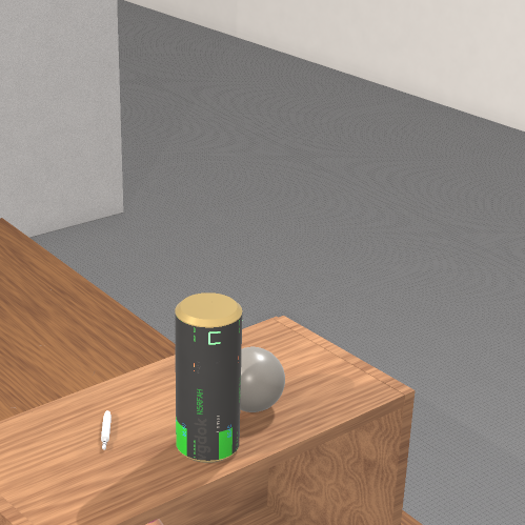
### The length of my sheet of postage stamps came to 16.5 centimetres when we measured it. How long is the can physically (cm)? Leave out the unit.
14

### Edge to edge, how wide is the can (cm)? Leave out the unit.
5.1

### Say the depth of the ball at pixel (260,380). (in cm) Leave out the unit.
113.8

